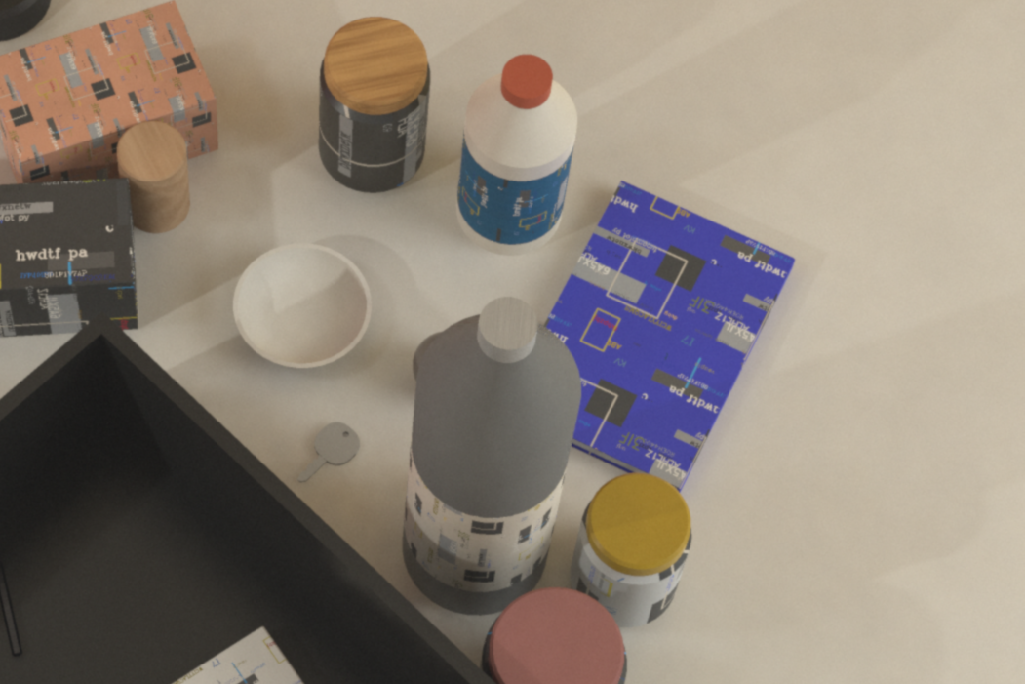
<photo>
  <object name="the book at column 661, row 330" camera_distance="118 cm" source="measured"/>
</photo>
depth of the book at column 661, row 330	118 cm
